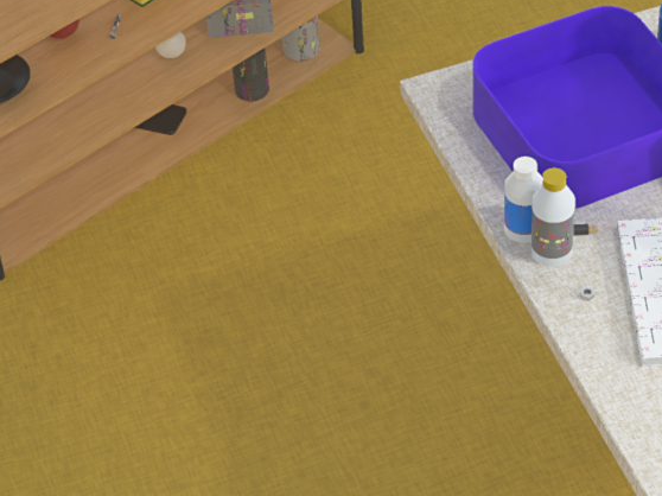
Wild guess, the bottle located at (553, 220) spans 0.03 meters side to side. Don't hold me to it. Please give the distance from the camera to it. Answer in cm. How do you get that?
Actual size ≈ 5.3 cm
Opposite edges: (531, 216), (573, 218)
Apparent size = √((573 − 531)² + (218 − 216)²) = 42 px
Focal length ≈ 2140 px
Distance = focal length × actual size / apparent size = 2140 × 5.3 / 42 = 270.0 cm
